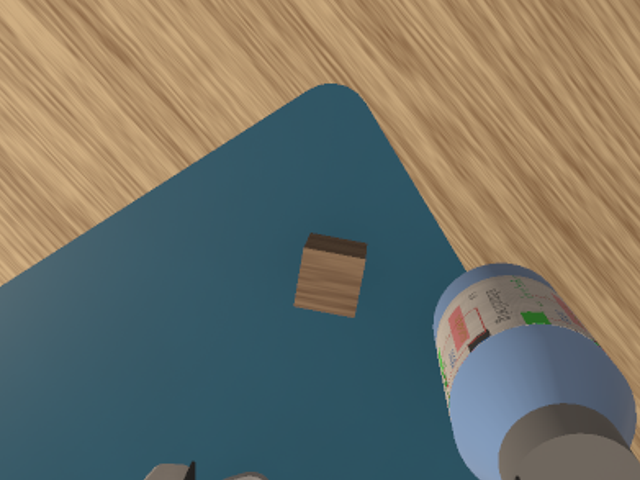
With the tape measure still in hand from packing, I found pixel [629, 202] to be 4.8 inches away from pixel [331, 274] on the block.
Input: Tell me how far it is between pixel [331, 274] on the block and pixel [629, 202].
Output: According to the information above, 4.8 inches.
